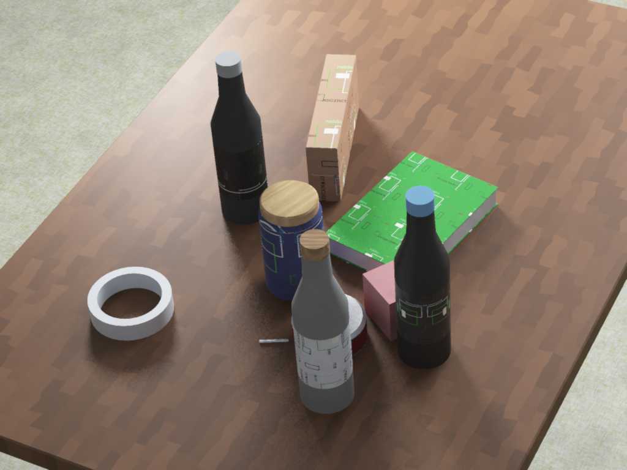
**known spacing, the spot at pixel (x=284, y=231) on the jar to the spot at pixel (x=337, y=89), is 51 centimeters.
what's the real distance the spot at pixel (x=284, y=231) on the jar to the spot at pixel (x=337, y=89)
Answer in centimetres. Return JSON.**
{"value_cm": 51}

